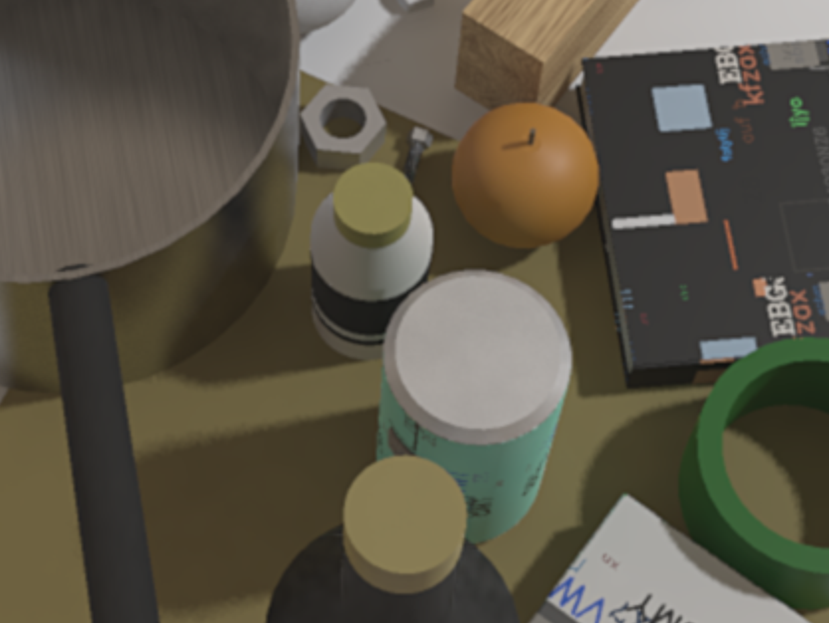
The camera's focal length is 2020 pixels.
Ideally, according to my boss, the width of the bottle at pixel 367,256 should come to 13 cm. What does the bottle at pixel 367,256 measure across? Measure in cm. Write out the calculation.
Depth ≈ 77.7 cm
Edge pixels: (312, 260), (429, 260)
Apparent size = 429 − 312 = 117 px
Actual size = depth × apparent size / focal length = 77.7 × 117 / 2020 = 4.5 cm
